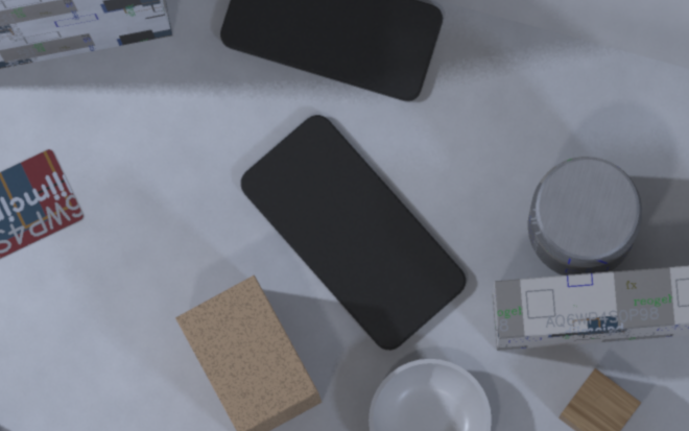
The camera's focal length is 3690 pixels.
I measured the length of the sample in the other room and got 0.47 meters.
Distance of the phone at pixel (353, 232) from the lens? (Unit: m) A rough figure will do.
The depth is 2.5 meters.
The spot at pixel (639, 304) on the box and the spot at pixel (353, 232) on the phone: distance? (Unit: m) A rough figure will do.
Around 0.2 meters.
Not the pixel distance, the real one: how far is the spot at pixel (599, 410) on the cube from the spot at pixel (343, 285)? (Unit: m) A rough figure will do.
About 0.2 meters apart.
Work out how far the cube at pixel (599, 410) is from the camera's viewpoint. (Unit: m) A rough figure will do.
It's roughly 2.5 meters from the lens.
